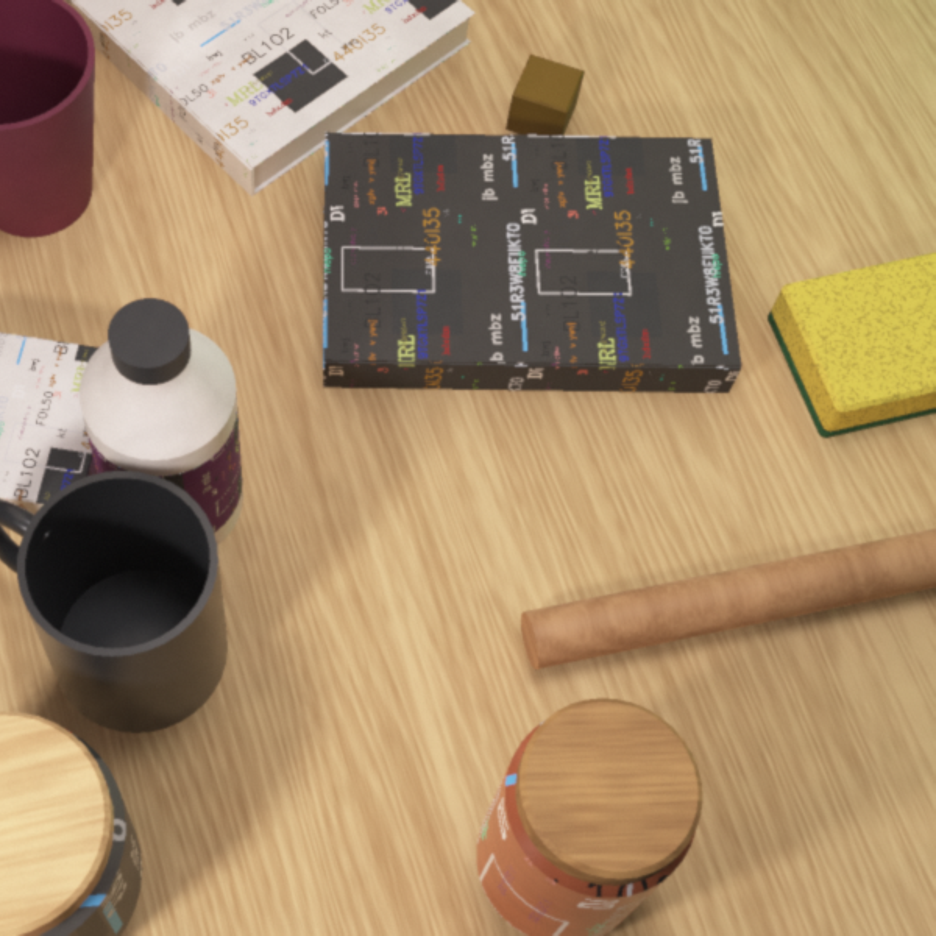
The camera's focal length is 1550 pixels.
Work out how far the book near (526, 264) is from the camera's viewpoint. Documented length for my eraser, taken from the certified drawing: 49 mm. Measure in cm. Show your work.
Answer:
True size ≈ 18.9 cm
Edge pixels: (323, 260), (727, 265)
Size in pixels = √((727 − 323)² + (265 − 260)²) = 404 px
Depth = focal length × true size ÷ size in pixels = 1550 × 18.9 ÷ 404 = 72.5 cm
